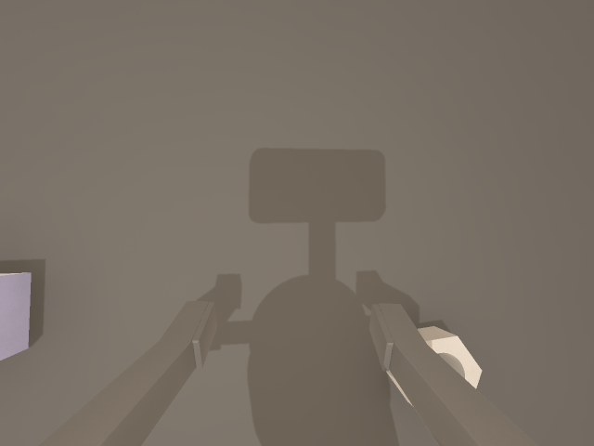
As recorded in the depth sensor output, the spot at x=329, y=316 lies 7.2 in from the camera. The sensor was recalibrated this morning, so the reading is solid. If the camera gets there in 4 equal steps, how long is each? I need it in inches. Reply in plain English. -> It works out to 1.8 in.
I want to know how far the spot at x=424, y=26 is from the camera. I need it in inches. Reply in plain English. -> 8.3 in.
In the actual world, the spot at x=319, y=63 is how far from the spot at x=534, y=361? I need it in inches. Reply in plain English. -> 9.6 in
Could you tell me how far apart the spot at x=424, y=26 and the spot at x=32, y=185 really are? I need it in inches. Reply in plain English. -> I get 10.5 in.
